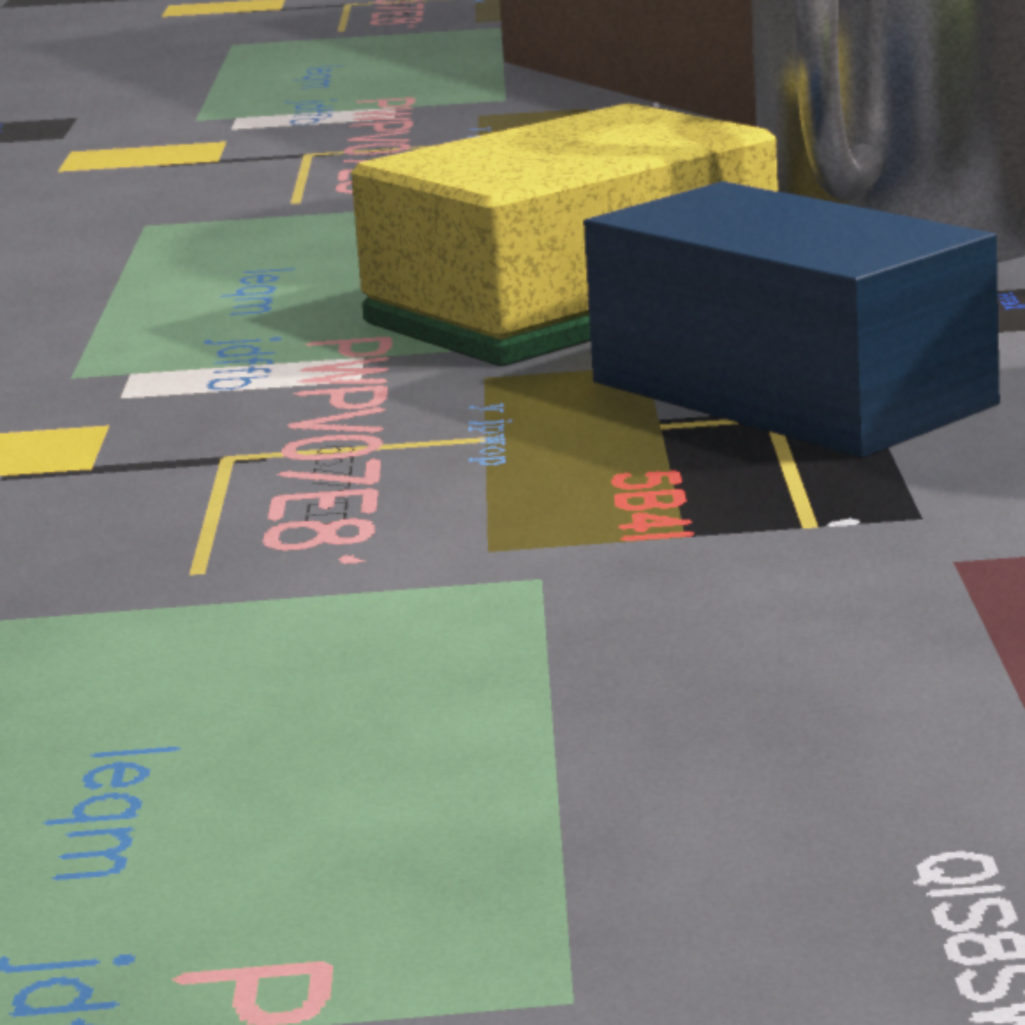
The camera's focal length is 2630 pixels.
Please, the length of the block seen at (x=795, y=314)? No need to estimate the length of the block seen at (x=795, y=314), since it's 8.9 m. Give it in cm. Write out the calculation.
8.9 m can't be right, so I'll go by the picture.
Distance ≈ 54.8 cm
Edges: (586, 280), (996, 358)
Apparent size = √((996 − 586)² + (358 − 280)²) = 417 px
Actual size = distance × apparent size ÷ focal length = 54.8 × 417 ÷ 2630 = 8.7 cm
